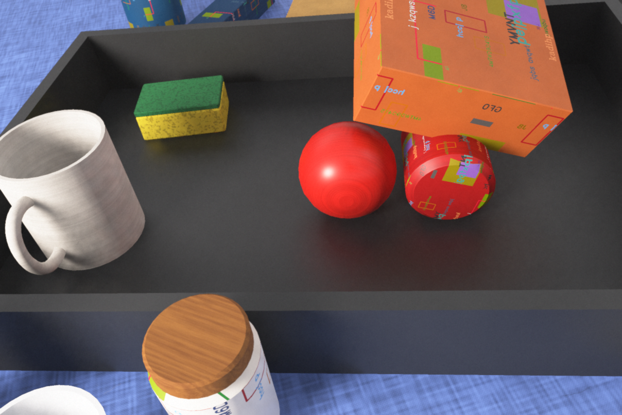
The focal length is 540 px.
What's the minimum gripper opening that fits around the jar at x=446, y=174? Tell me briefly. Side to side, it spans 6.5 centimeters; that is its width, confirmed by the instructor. 6.5 centimeters wide.
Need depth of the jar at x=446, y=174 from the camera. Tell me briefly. 39.5 centimeters.
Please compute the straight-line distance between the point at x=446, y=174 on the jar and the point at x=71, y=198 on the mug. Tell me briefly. 27.2 centimeters
